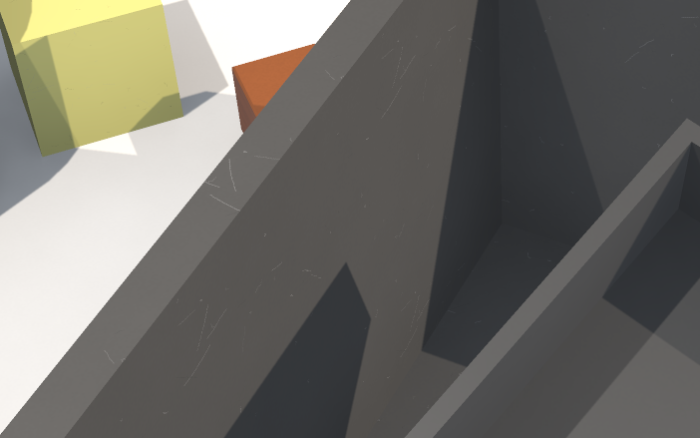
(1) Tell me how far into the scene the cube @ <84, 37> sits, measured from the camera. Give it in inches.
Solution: 20.2 in
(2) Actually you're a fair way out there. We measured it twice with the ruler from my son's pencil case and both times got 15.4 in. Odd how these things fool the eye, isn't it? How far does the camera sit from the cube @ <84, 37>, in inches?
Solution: 15.4 in
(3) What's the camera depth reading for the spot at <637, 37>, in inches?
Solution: 12.9 in
